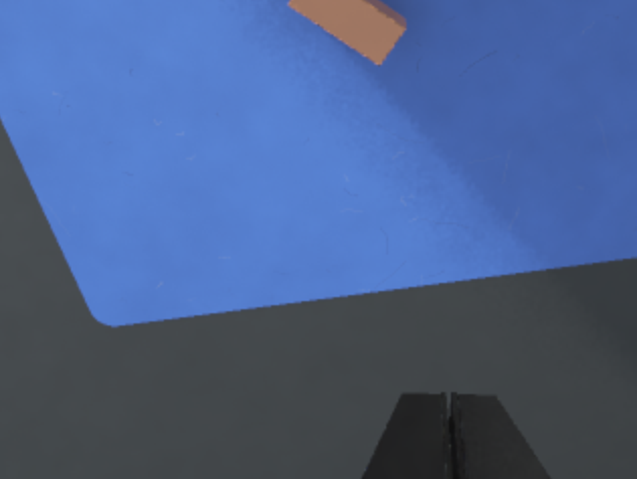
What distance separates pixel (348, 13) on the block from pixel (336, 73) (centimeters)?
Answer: 4.5
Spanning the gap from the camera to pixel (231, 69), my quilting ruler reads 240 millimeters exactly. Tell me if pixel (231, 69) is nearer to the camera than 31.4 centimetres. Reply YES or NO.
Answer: YES
